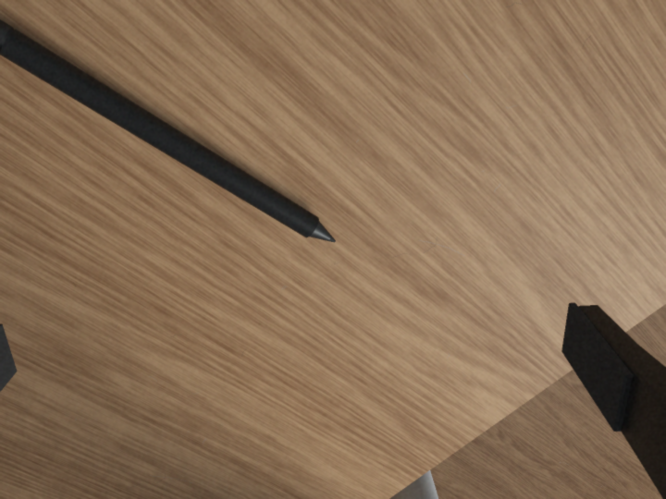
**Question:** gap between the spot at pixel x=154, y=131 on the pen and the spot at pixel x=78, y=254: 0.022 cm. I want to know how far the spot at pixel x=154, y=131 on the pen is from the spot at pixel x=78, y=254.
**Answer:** 0.022 cm can't be right. It looks like about 6.4 cm.

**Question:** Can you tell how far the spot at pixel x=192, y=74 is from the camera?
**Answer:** 19.2 cm

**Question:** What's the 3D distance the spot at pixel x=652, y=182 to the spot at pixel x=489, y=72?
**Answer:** 8.7 cm

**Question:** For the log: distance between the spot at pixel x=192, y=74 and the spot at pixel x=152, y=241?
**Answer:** 6.7 cm

